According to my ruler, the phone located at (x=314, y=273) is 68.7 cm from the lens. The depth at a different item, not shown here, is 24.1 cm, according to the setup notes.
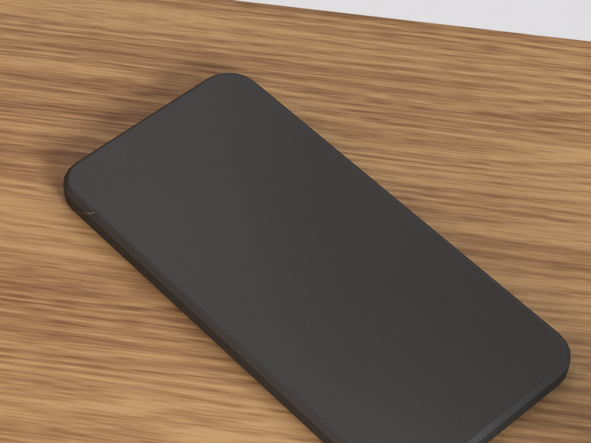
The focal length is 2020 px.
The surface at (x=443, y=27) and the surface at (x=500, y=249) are 10.9 cm apart.
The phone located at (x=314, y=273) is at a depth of 68.7 cm.
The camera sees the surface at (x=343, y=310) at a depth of 67.7 cm.
